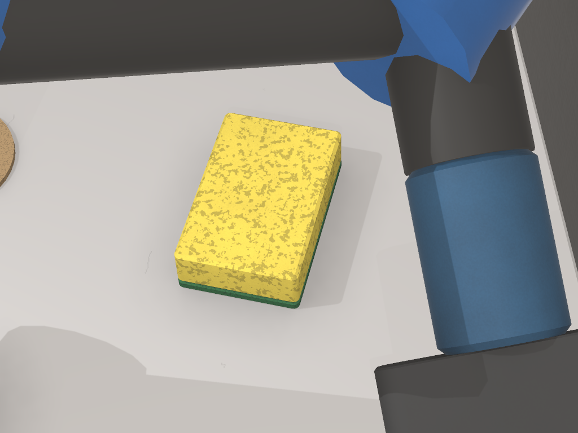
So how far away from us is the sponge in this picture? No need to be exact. 88cm or so.
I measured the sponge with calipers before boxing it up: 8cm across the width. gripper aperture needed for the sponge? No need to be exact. From what you told me, 8cm.
